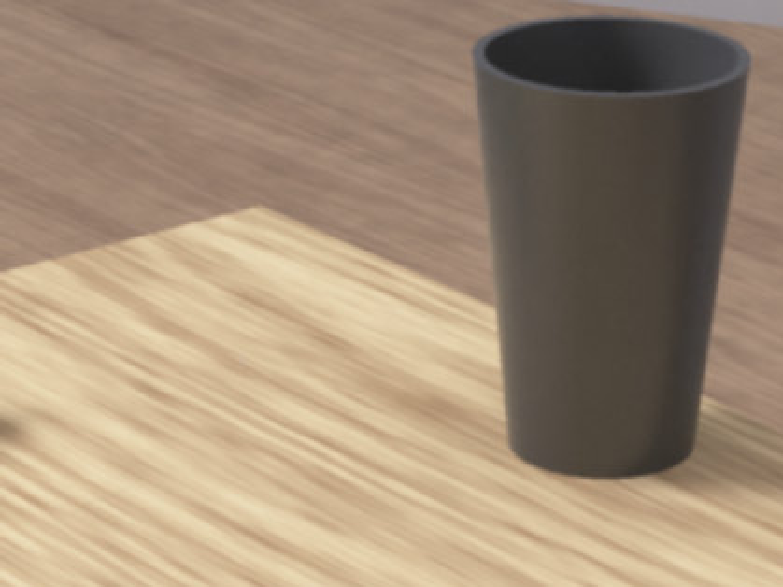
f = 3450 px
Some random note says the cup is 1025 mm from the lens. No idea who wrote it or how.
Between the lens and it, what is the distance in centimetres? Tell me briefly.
About 88.4 cm.
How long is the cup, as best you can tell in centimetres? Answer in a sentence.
It measures roughly 12.6 cm.
